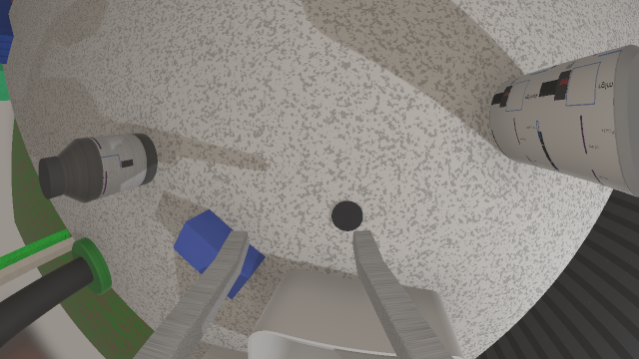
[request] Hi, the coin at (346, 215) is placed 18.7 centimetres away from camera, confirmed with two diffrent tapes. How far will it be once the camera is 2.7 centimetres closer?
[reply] 16 centimetres.
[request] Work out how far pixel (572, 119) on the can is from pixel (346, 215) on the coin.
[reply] 15.7 centimetres.
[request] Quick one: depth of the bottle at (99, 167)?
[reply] 14.1 centimetres.
